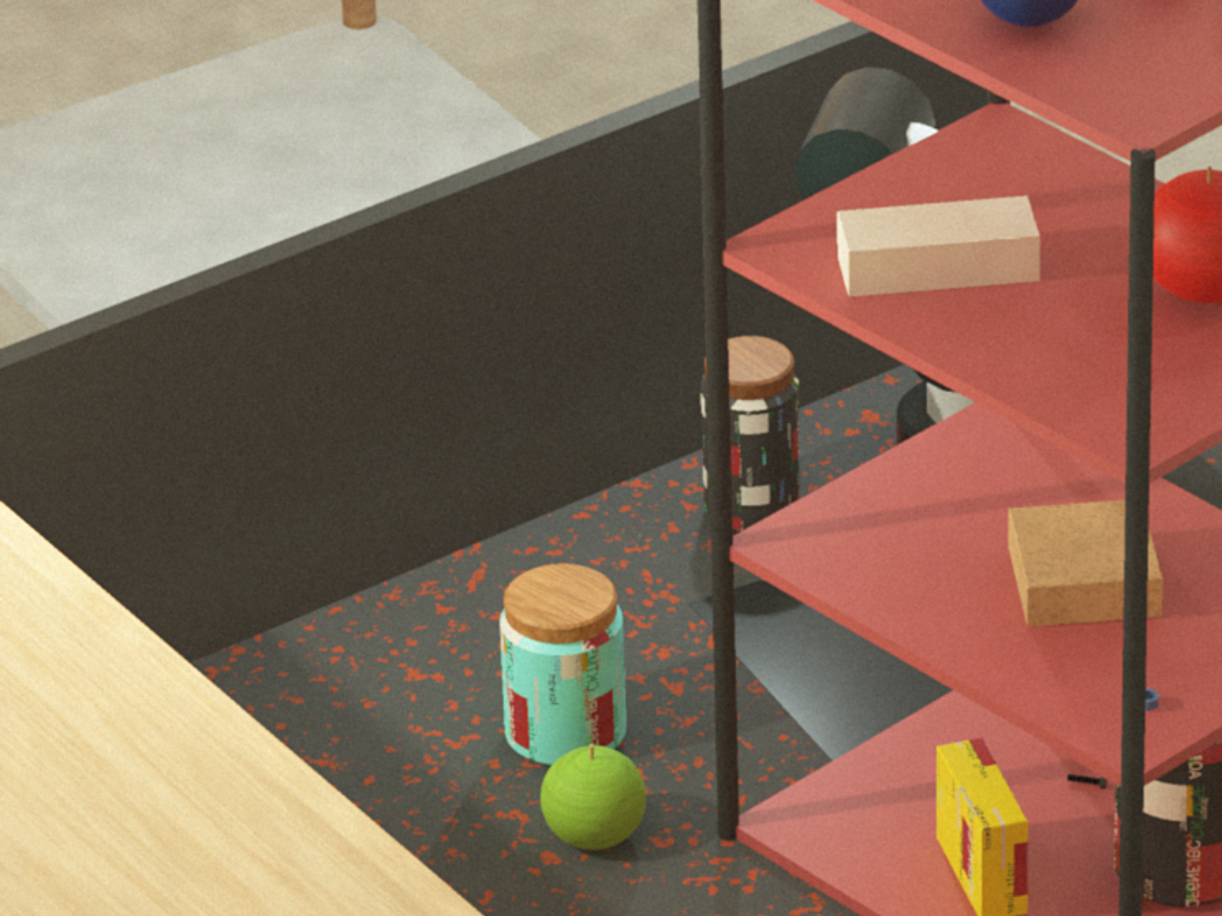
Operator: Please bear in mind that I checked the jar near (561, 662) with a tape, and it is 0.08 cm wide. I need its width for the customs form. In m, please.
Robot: Roughly 0.08 m. The 0.08 cm figure must have the wrong number or unit.
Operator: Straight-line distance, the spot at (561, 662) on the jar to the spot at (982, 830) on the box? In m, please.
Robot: About 0.32 m
